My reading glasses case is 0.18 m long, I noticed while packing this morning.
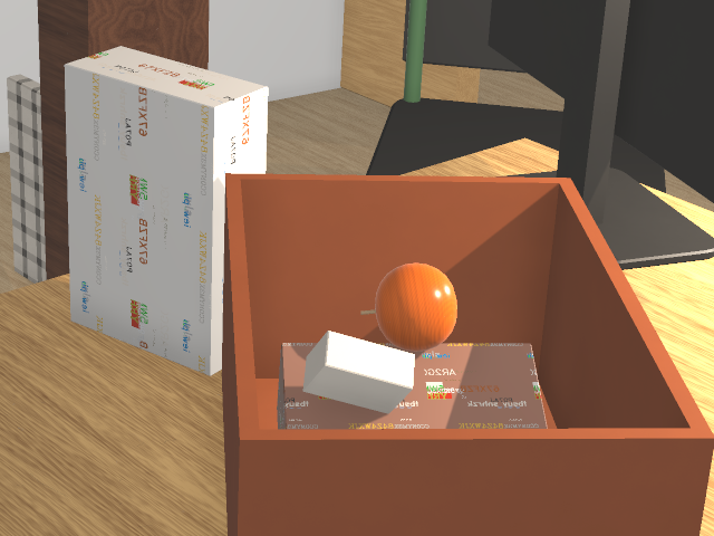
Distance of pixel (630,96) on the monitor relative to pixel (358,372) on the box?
Looks like 0.563 m.
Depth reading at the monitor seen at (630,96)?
Approximately 1.504 m.
